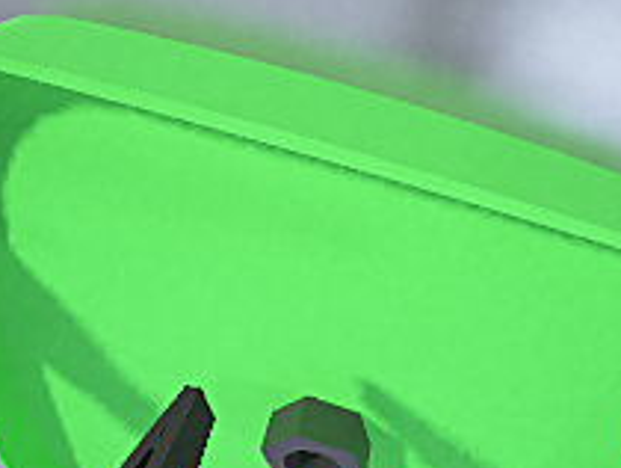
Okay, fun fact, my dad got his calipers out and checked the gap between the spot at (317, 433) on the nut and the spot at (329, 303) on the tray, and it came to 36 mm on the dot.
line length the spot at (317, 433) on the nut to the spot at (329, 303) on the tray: 36 mm
